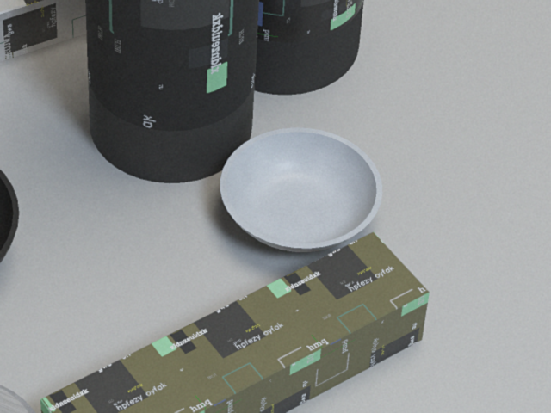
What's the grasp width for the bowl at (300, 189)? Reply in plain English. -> My estimate is 8.3 cm.
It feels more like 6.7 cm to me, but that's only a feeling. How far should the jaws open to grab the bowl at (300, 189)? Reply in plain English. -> Around 8.3 cm, I'd say.
